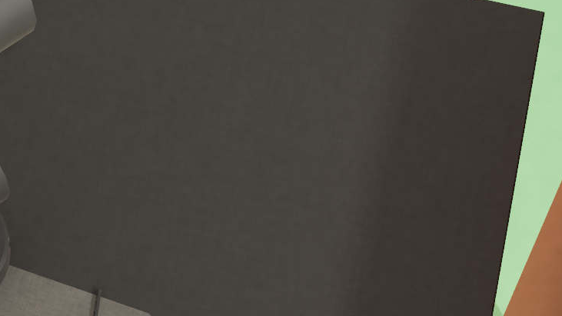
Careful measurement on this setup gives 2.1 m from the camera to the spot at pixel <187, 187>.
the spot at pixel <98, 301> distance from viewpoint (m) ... 2
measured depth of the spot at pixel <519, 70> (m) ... 2.2
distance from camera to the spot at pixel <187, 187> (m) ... 2.1
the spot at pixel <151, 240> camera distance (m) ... 2.1
